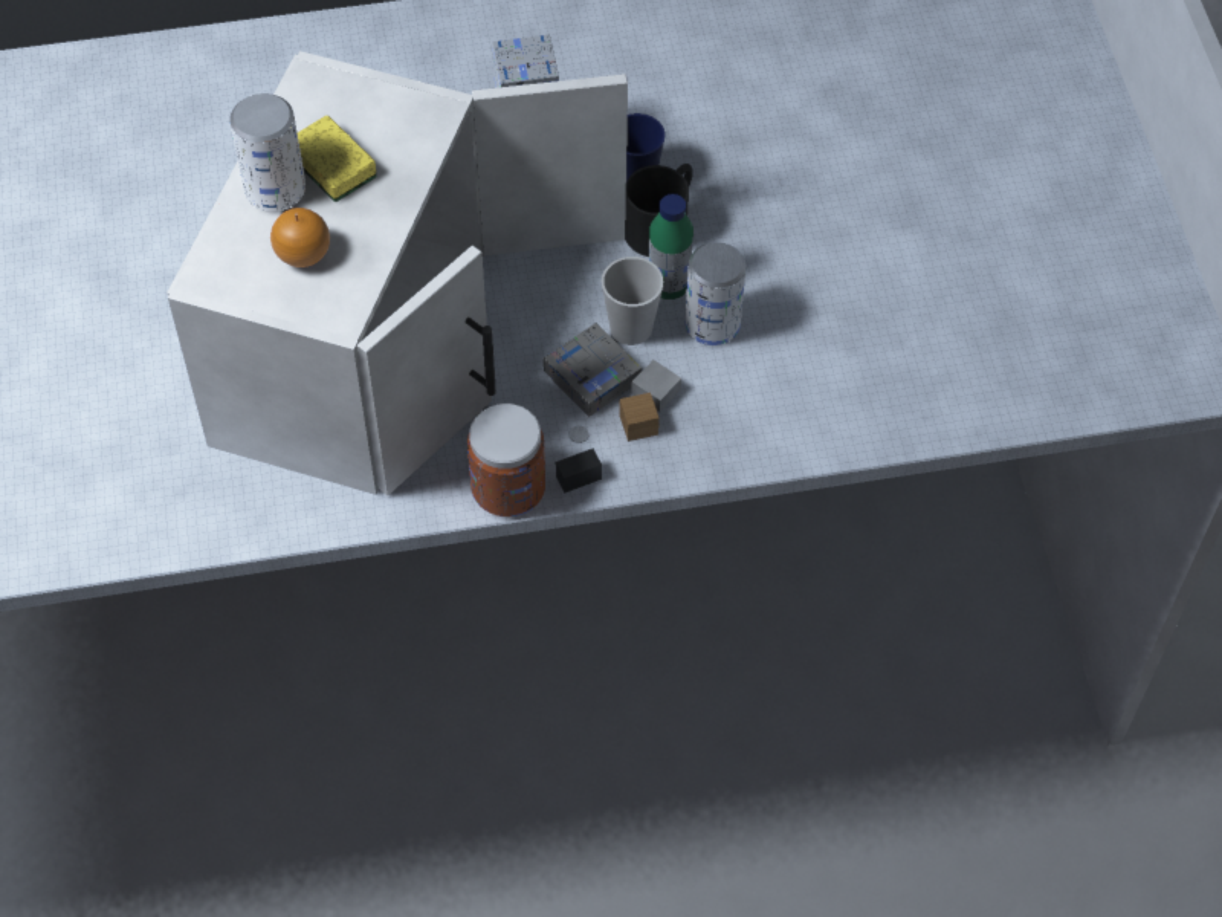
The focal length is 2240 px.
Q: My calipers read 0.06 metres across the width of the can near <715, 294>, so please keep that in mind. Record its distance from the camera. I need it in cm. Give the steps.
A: Real size ≈ 6.0 cm, as given
Endpoints: (688, 292), (743, 295)
Size in the image = √((743 - 688)² + (295 - 292)²) = 55 px
Distance from the camera = focal length · real size / size in the image = 2240 · 6.0 / 55 = 244.4 cm
